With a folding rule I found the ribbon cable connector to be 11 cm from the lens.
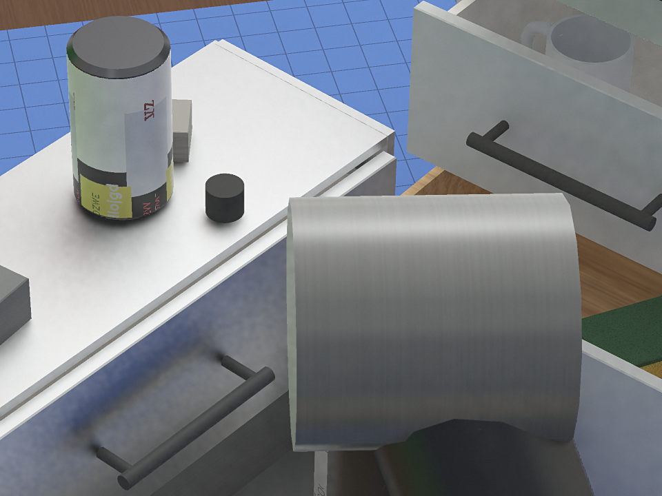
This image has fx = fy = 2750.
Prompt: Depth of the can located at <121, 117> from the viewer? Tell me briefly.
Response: The can located at <121, 117> sits about 173.9 cm away.

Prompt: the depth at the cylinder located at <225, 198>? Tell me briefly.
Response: It's 178.4 cm away.

